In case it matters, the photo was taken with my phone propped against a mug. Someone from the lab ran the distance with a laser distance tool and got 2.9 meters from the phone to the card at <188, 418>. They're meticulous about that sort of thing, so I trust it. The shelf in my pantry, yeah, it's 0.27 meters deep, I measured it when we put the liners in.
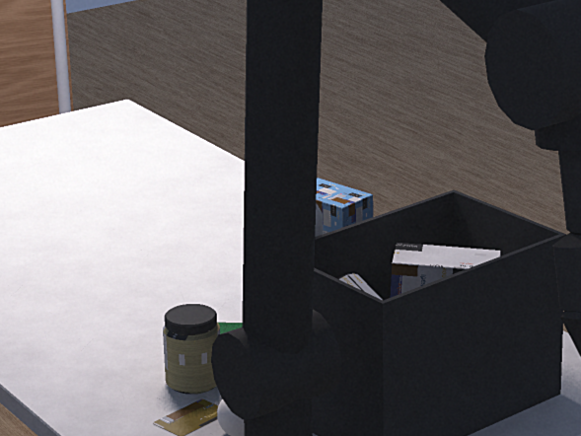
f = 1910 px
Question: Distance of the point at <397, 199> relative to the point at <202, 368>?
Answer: 3.63 meters

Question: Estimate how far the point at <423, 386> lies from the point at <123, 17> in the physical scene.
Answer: 6.1 meters

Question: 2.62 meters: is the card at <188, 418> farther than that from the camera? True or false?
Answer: true

